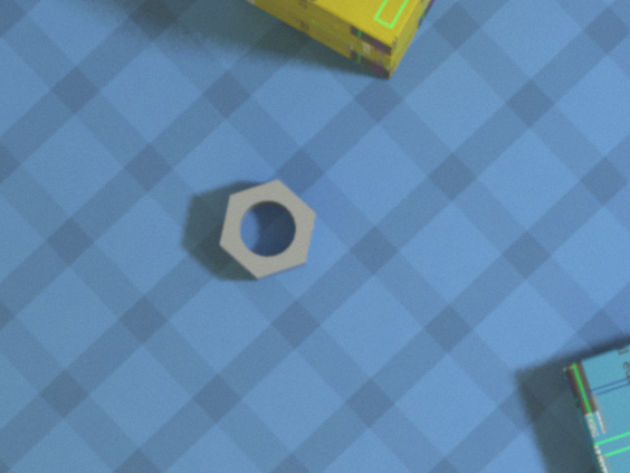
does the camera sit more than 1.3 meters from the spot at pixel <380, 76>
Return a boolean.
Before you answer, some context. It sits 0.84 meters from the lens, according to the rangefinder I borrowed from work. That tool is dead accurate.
false
